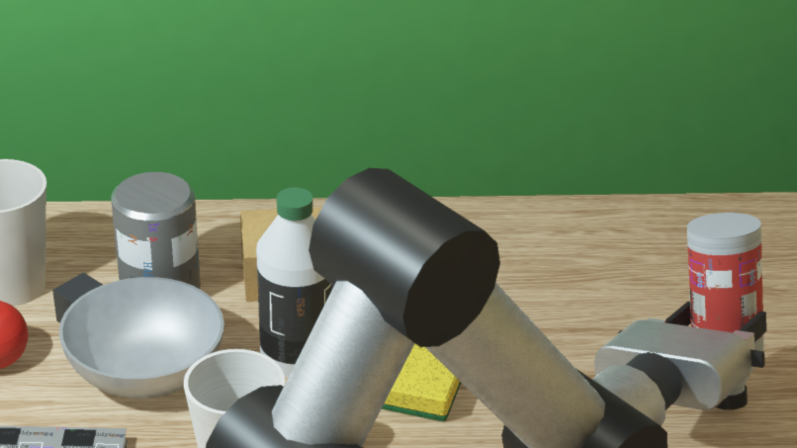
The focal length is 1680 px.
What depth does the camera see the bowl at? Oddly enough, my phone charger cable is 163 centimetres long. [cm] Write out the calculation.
True size ≈ 13.9 cm
Edges: (59, 337), (221, 337)
Size in pixels = 221 − 59 = 162 px
Depth = focal length × true size / size in pixels = 1680 × 13.9 / 162 = 144.1 cm
